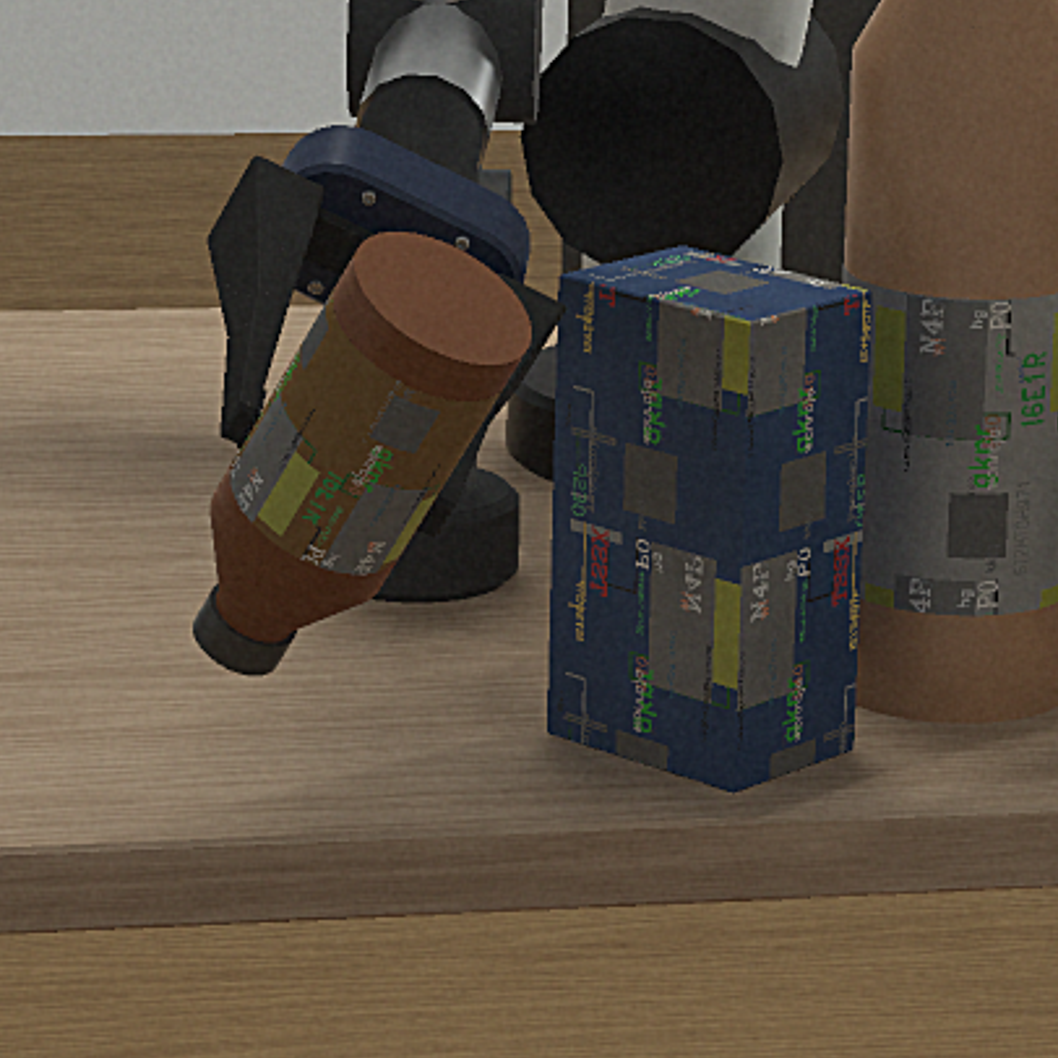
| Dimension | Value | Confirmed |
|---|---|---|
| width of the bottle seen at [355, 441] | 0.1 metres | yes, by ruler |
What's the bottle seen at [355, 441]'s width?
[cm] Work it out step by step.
Real size = 10.0 cm (your figure)
Answer: 10.0 cm
